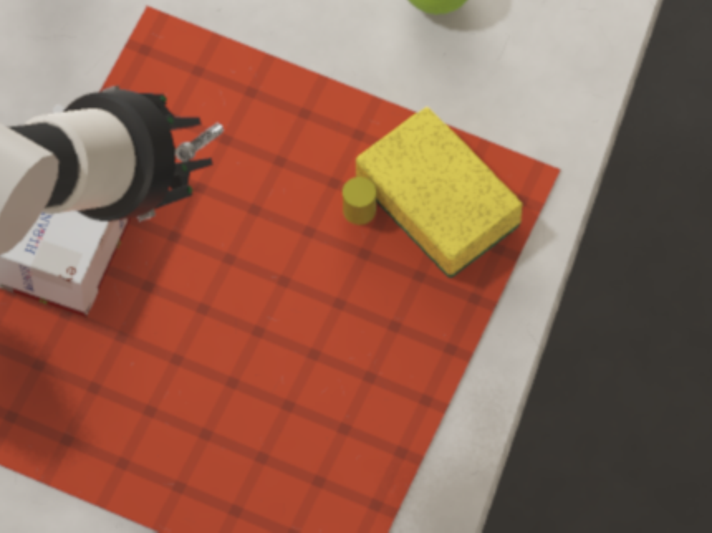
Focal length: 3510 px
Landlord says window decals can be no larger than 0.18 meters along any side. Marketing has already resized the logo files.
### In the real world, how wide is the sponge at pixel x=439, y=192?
0.08 meters.

